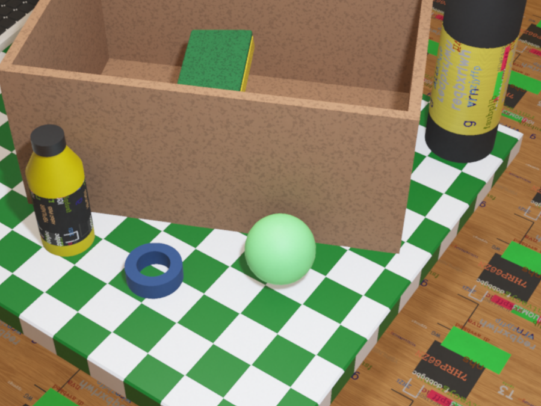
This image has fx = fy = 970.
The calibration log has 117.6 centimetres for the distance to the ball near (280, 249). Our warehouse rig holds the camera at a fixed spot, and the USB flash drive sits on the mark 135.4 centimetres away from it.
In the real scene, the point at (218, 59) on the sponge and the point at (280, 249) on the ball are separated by 33.5 centimetres, point to point.
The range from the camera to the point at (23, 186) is 136.3 centimetres.
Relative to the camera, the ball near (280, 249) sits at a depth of 117.6 centimetres.
